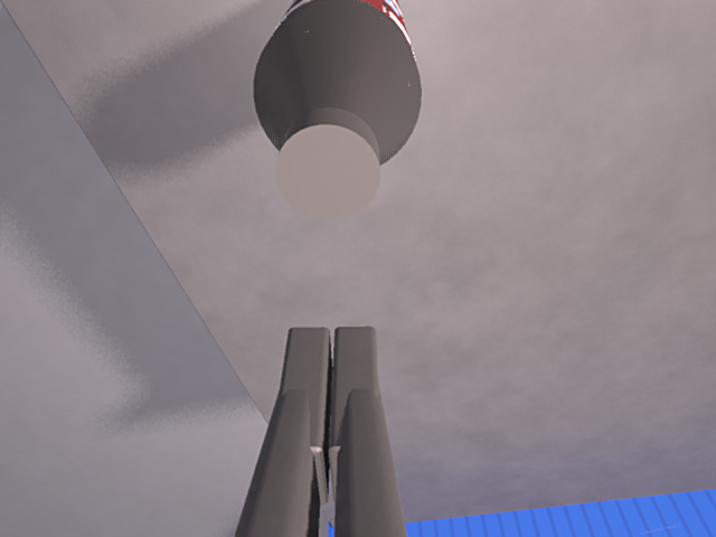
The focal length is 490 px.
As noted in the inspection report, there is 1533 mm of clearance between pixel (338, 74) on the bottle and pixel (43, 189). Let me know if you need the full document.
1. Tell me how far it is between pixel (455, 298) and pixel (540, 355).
about 128 mm
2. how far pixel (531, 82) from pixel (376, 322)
about 260 mm
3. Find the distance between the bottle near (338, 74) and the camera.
about 164 mm
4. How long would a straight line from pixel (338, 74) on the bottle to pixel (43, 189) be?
1533 mm
